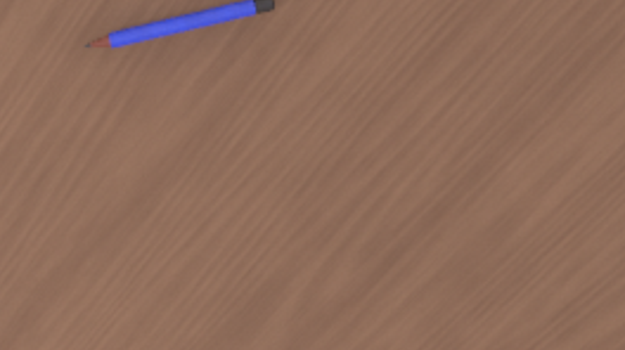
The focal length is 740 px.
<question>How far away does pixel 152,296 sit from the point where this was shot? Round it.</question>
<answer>18 inches</answer>
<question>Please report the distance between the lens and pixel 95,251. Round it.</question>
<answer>17 inches</answer>
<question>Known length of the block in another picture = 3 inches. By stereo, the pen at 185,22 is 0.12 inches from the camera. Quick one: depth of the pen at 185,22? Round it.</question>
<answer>That 0.12 inches doesn't fit this picture. I'd estimate 15 inches.</answer>
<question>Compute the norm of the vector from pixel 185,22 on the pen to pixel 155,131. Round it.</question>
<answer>3 inches</answer>
